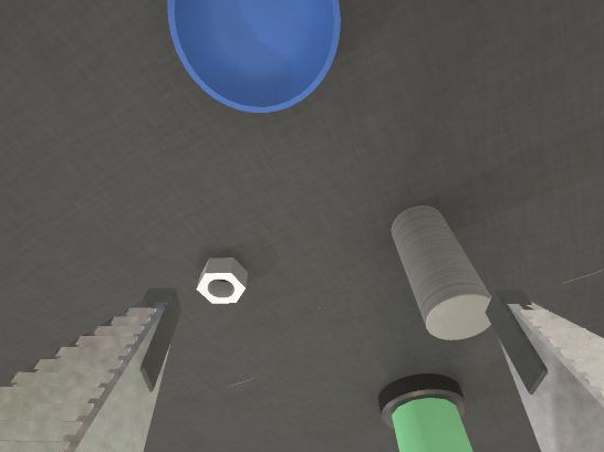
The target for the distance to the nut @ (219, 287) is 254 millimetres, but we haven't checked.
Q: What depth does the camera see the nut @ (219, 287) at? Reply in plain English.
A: The nut @ (219, 287) has a depth from the camera of 279 millimetres.
